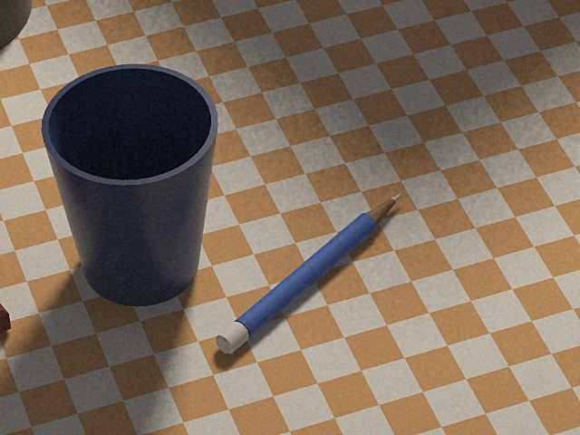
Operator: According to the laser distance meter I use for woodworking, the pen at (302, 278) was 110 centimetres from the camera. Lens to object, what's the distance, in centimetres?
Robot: 110 centimetres.
